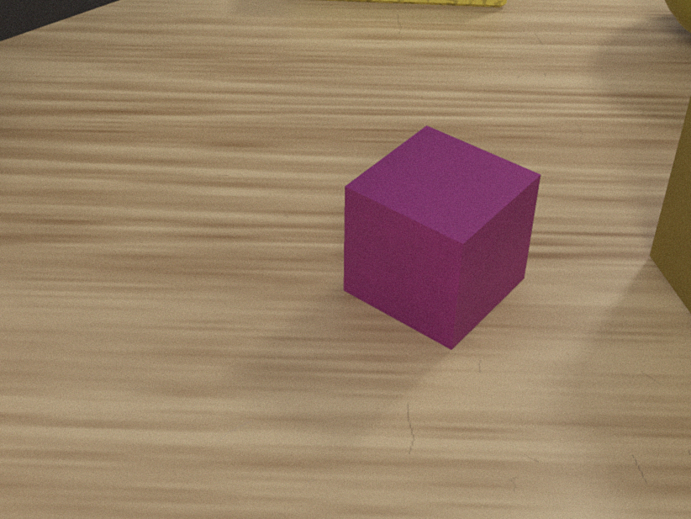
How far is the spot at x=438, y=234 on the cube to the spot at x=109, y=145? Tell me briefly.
Approximately 136 mm.

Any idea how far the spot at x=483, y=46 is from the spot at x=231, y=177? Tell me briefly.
120 mm

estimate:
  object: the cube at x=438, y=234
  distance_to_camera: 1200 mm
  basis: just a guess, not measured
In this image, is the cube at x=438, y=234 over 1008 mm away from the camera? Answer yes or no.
no

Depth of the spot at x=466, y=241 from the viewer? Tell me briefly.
248 mm, roughly.

